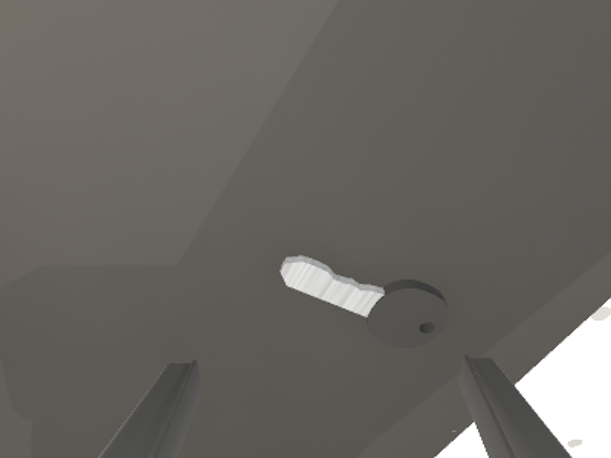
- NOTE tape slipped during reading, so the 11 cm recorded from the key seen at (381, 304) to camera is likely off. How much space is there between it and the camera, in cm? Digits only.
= 10
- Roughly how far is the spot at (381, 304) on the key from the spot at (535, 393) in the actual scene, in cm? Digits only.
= 7
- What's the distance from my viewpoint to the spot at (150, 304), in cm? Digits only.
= 11
